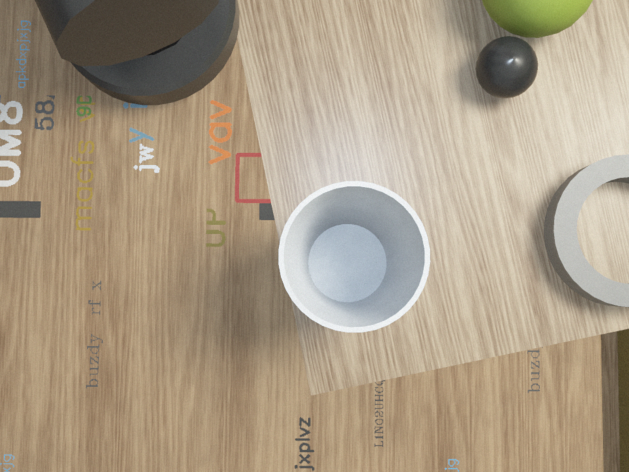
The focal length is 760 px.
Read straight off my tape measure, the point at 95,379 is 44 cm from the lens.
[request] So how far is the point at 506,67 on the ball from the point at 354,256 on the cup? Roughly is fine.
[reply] 14 cm
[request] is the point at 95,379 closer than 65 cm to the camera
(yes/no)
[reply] yes
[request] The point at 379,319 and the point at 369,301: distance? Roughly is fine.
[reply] 6 cm
